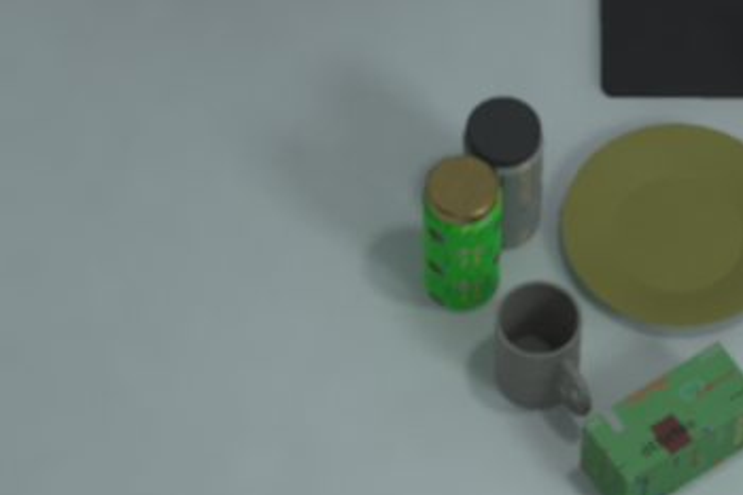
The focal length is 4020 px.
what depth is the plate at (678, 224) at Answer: Roughly 3.3 m.
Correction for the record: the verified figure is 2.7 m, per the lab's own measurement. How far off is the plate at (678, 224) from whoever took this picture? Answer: 2.7 m.
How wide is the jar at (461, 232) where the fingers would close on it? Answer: Roughly 0.05 m.
